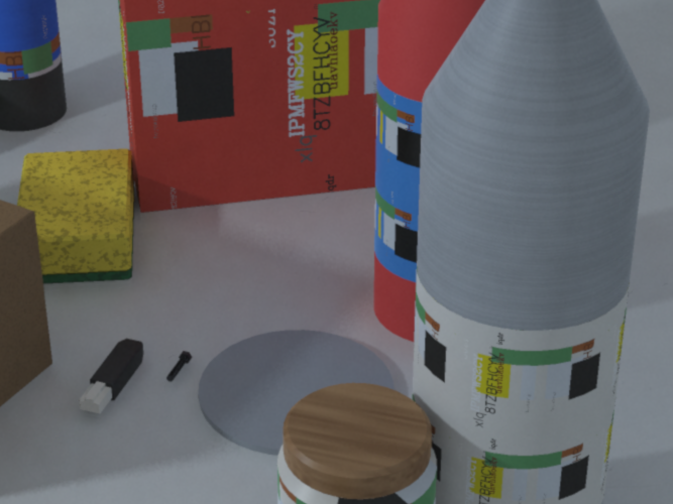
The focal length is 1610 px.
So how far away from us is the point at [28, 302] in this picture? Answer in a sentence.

Seen from the camera, the point at [28, 302] lies at a depth of 842 millimeters.

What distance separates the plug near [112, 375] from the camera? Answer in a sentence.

Along the camera's viewing axis, the plug near [112, 375] is 850 millimeters out.

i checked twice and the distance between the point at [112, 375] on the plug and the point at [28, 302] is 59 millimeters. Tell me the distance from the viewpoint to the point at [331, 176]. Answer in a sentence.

The depth of the point at [331, 176] is 1029 millimeters.

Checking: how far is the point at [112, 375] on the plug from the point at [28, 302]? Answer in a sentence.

As the crow flies, the point at [112, 375] on the plug to the point at [28, 302] is 59 millimeters.

